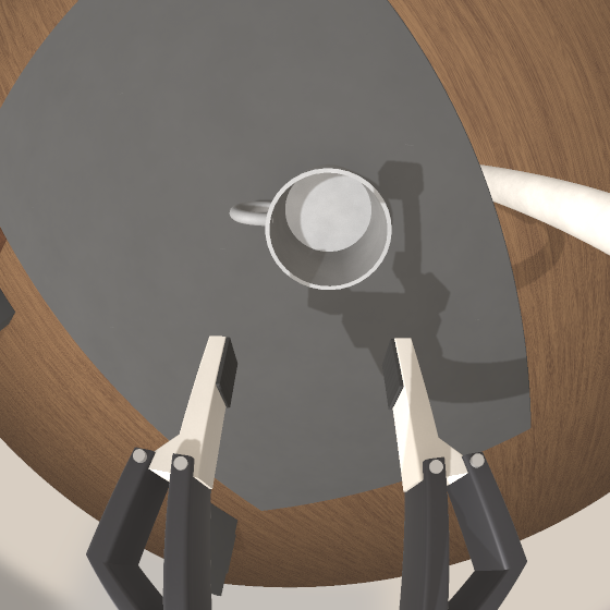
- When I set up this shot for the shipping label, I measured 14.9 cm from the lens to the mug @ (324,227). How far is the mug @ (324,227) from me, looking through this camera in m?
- 0.149 metres
